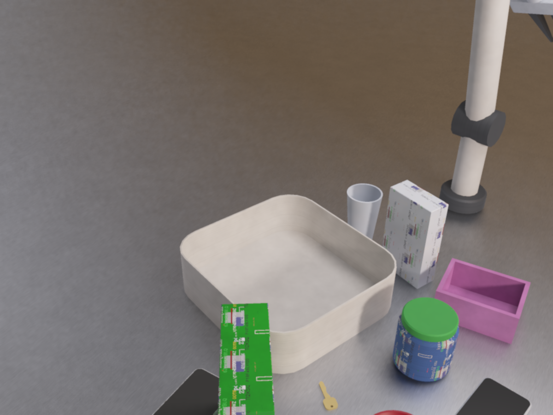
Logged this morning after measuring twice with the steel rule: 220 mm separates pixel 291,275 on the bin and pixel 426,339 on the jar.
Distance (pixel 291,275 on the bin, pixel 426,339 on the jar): 220 mm.
